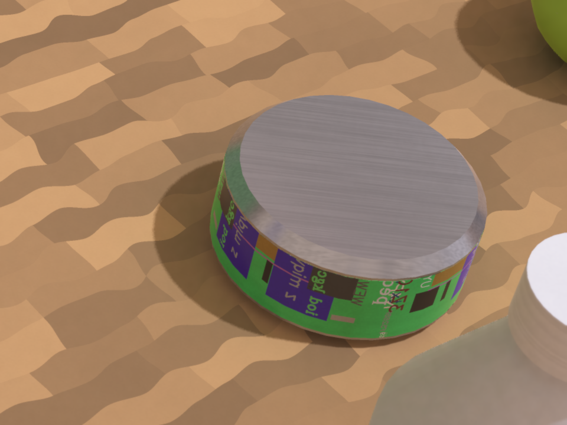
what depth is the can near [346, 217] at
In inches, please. approx. 21.6 inches
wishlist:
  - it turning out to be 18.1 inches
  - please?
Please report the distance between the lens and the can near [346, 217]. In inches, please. approx. 21.6 inches
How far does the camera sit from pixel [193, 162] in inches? approx. 23.9 inches
